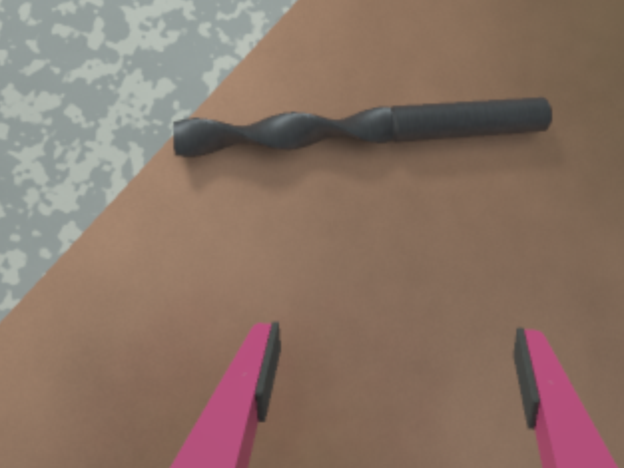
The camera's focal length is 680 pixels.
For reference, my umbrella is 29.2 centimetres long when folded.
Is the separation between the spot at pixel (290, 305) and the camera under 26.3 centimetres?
yes
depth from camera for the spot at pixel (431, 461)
19.8 centimetres
